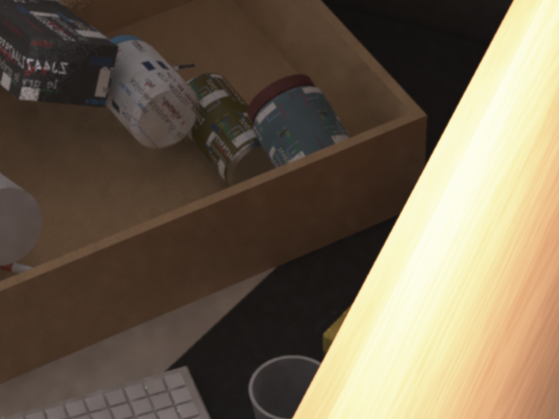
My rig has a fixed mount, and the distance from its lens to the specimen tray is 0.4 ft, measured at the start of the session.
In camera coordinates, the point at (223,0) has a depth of 8.8 ft.
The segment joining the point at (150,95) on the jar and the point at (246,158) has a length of 0.4 ft.
